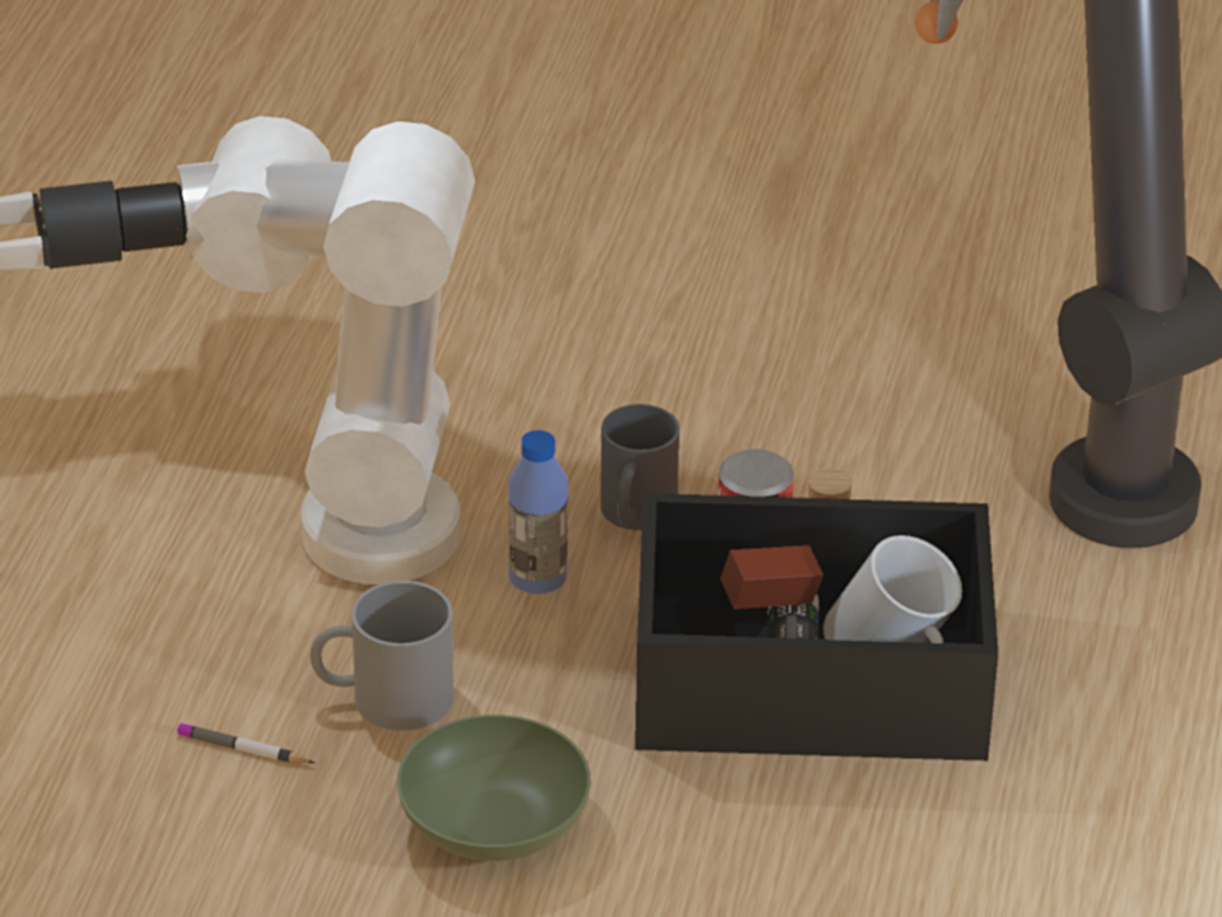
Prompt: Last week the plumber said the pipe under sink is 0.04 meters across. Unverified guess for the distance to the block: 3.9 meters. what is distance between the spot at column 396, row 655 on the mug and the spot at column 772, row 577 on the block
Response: 0.33 meters

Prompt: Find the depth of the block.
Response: 3.35 meters

